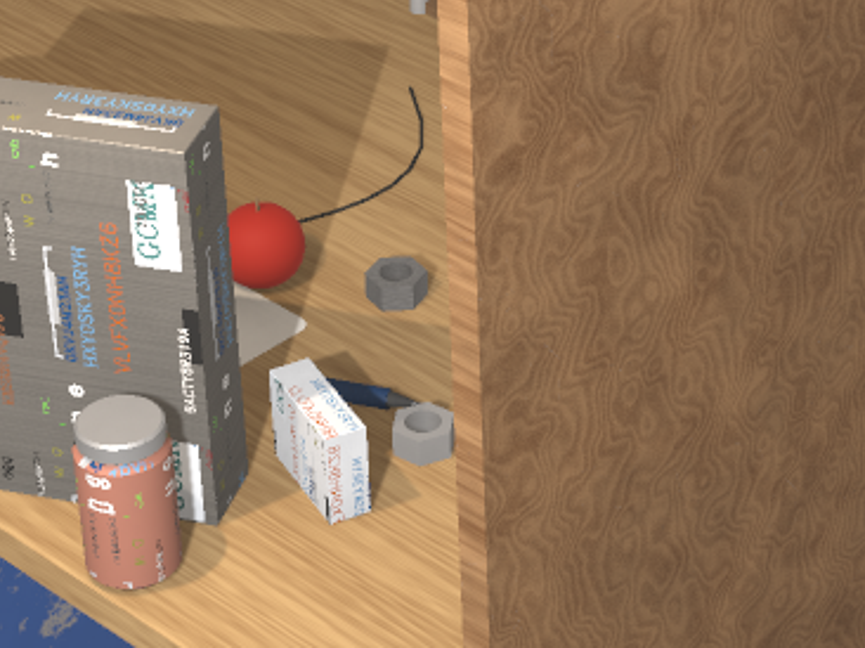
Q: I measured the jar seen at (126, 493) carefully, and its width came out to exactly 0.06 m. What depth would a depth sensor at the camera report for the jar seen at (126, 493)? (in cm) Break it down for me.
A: Real span = 6.0 cm, as given
Endpoints: (79, 496), (175, 487)
Span in the image = √((175 - 79)² + (496 - 487)²) = 96 px
Focal length ≈ 3150 px
Distance = focal length · real span / span in the image = 3150 · 6.0 / 96 = 196.9 cm
